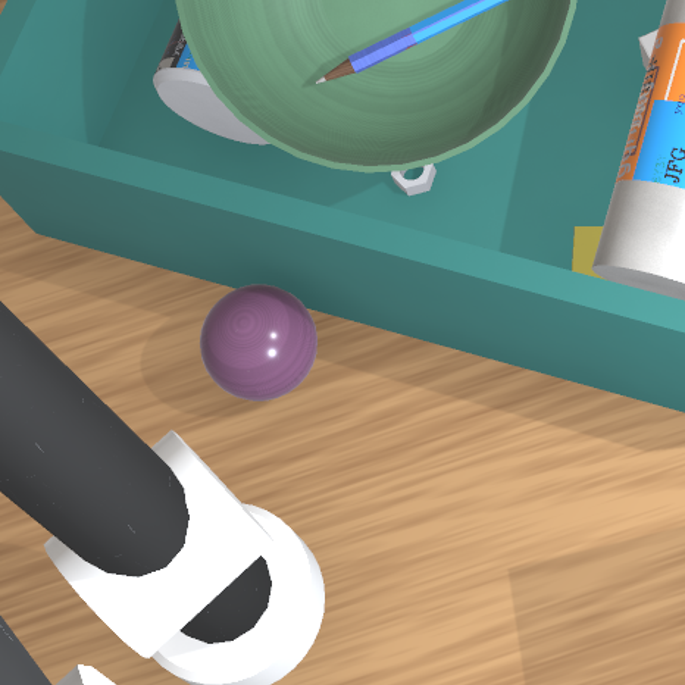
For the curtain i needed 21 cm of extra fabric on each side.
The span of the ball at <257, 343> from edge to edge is 5.5 cm.
